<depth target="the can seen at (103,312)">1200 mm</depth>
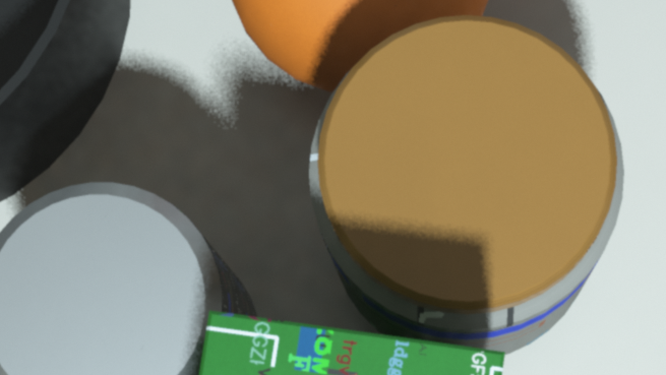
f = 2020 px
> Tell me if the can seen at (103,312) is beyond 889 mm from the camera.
yes
